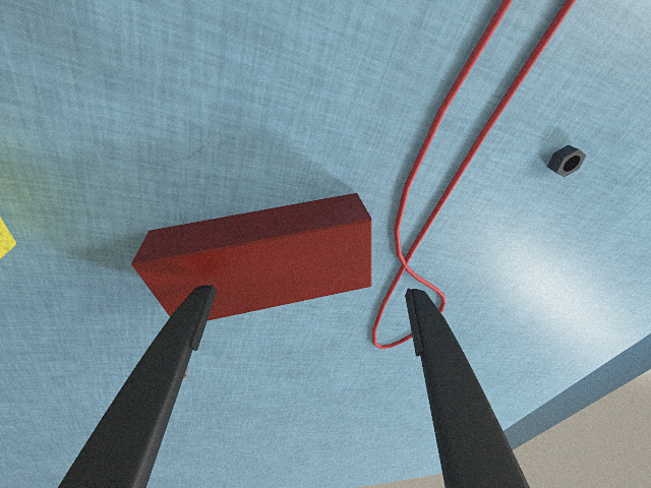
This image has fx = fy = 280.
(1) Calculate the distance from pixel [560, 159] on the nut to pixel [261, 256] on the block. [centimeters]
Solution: 15.4 cm.
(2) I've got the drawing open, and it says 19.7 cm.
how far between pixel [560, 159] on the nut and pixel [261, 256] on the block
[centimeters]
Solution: 19.7 cm.
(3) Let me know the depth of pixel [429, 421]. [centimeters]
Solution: 46.8 cm.
